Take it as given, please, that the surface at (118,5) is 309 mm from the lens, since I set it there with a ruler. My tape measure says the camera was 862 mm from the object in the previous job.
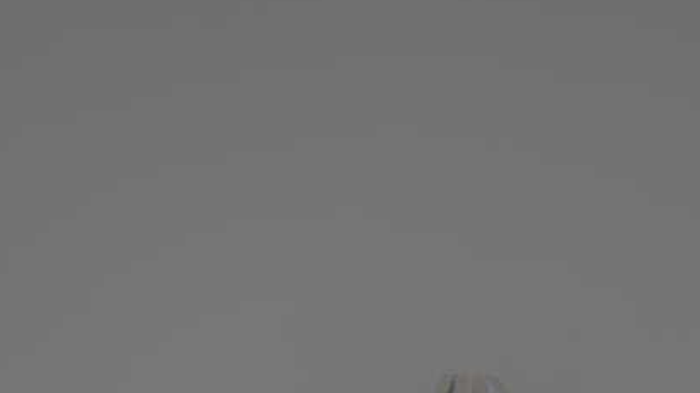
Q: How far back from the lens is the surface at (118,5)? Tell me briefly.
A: It's 309 mm, as stated.
